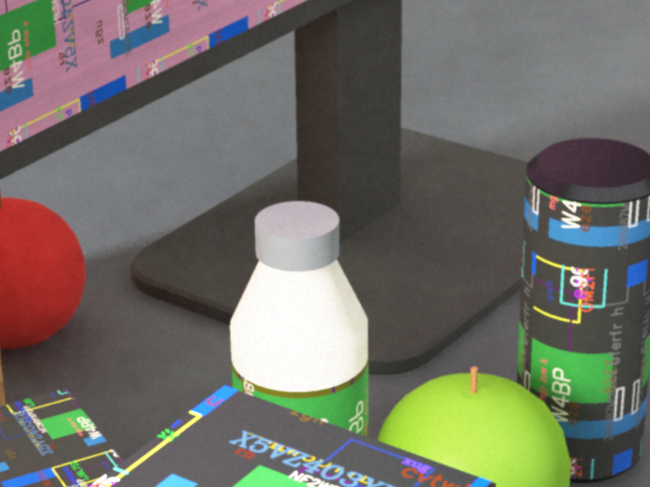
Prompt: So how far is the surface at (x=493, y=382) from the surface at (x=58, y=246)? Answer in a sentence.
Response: Measured point to point, the surface at (x=493, y=382) and the surface at (x=58, y=246) are 23.1cm apart.

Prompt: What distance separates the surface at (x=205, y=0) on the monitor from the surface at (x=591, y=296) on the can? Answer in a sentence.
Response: A straight line from the surface at (x=205, y=0) on the monitor to the surface at (x=591, y=296) on the can would be 20.1cm long.

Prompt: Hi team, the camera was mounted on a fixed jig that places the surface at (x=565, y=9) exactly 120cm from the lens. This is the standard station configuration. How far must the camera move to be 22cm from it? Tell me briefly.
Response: It works out to 98cm.

